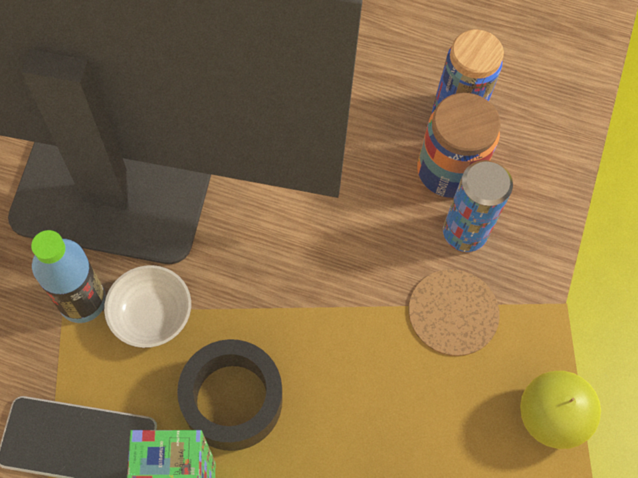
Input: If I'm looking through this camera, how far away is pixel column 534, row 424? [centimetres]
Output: 93 centimetres or so.
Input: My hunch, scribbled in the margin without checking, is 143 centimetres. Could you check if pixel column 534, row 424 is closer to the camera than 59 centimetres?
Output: No
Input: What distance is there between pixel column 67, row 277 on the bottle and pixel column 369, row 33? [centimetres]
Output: It's about 52 centimetres.
